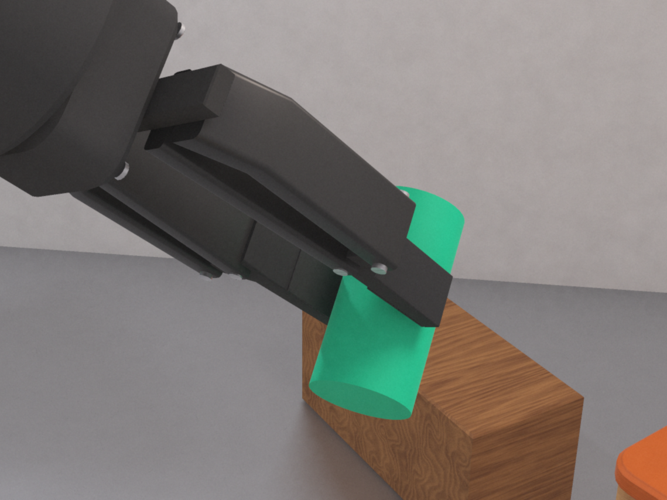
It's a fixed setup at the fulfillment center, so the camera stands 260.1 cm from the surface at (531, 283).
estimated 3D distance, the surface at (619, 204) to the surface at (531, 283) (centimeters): 27
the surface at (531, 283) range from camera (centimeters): 260.1
